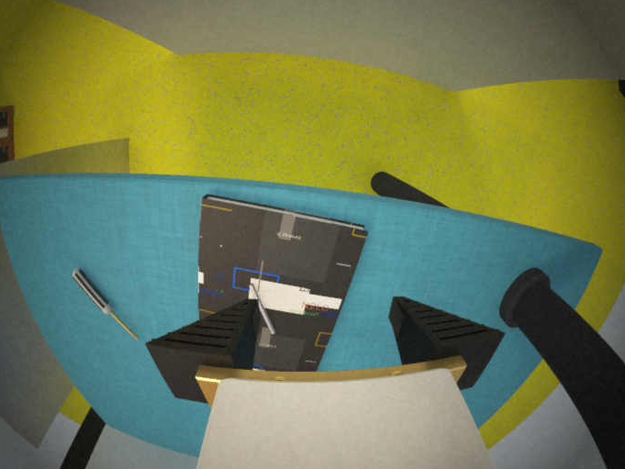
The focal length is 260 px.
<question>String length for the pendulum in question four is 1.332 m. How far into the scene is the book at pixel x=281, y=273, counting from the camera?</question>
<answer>0.221 m.</answer>
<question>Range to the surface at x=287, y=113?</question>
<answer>0.852 m.</answer>
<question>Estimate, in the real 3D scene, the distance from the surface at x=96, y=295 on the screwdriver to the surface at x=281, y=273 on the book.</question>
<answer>0.244 m.</answer>
